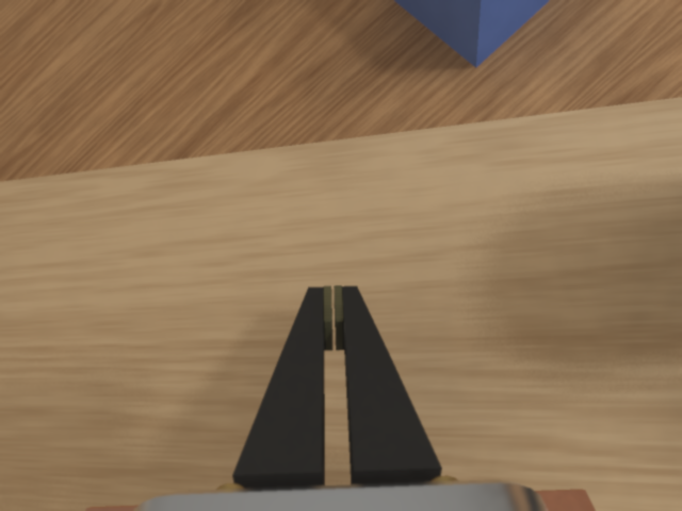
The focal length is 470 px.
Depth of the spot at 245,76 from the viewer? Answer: Approx. 8 in.
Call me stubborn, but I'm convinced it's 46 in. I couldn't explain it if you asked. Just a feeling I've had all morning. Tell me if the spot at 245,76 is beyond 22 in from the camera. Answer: No.
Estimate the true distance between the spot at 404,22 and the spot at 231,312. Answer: Approx. 6 in.
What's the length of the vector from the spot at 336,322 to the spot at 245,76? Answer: Approx. 5 in.
